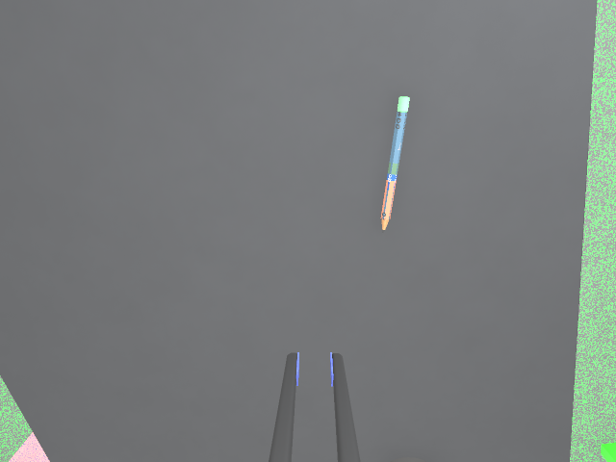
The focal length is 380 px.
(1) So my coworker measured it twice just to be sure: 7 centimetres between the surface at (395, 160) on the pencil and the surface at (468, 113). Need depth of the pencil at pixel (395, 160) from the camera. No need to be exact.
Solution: About 32 centimetres
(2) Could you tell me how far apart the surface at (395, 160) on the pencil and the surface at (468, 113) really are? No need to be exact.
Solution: 7 centimetres
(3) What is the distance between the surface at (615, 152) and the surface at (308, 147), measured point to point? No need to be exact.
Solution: About 91 centimetres
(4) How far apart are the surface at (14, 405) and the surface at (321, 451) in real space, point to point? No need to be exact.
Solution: About 118 centimetres
